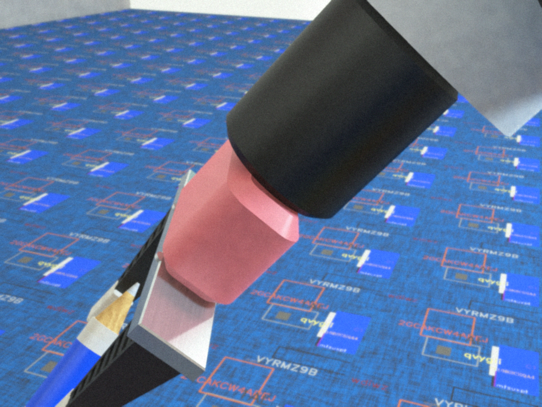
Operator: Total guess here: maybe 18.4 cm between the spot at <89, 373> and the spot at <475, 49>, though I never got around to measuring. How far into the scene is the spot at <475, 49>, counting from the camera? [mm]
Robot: 152
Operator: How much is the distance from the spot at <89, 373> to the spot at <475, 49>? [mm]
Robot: 145
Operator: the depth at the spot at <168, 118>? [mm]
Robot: 2011
